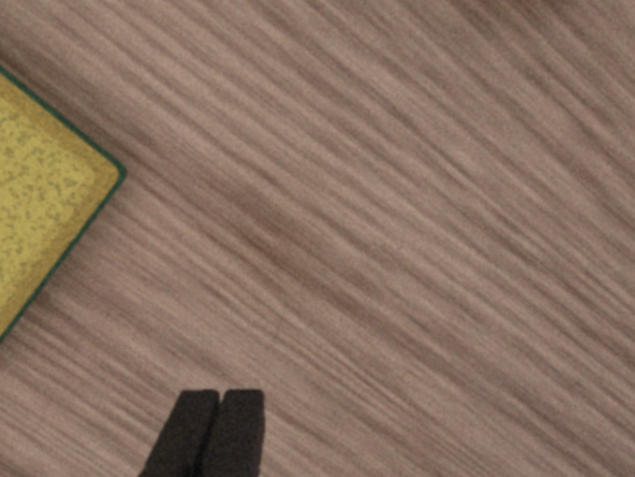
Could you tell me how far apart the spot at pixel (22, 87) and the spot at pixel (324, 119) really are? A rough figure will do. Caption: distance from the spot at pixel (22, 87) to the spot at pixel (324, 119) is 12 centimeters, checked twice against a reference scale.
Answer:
12 centimeters.
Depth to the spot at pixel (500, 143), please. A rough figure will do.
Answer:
19 centimeters.
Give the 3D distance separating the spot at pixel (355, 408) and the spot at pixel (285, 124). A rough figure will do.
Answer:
14 centimeters.
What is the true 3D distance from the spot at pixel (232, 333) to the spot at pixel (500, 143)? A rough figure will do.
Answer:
14 centimeters.
